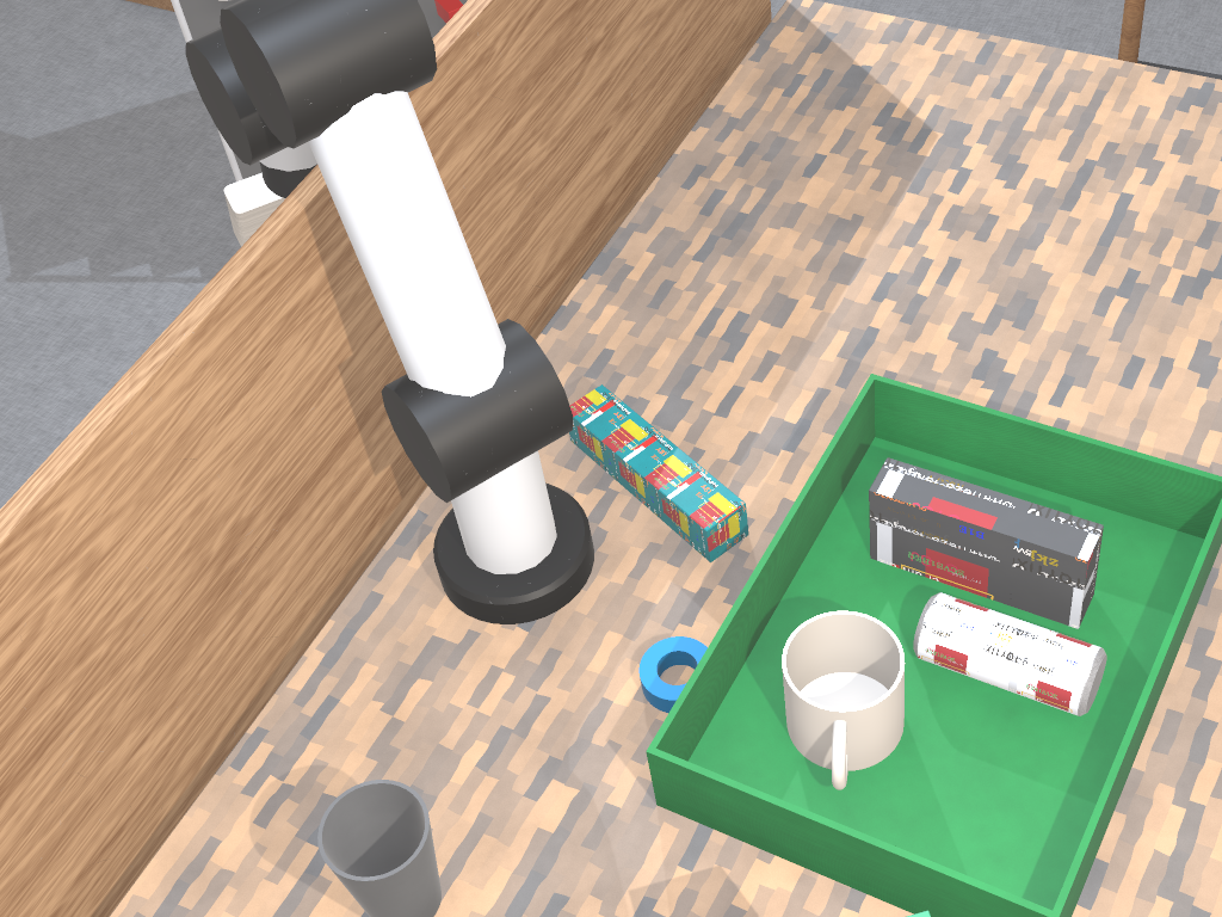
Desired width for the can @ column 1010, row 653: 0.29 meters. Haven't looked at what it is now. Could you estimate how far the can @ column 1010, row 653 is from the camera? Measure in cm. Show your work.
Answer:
Physical size ≈ 5.2 cm
Edge pixels: (997, 686), (1020, 620)
Size in pixels = sqrt((1020 - 997)^2 + (686 - 620)^2) = 70 px
Focal length ≈ 1730 px
Depth = focal length * physical size / size in pixels = 1730 * 5.2 / 70 = 128.5 cm
